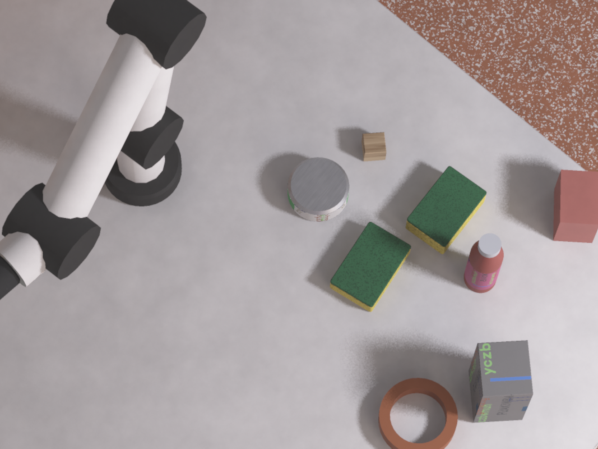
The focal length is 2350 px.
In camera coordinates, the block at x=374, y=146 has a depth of 10.7 feet.
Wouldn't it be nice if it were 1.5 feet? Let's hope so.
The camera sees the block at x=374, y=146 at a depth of 10.7 feet.
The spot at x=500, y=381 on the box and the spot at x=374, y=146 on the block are 1.3 feet apart.
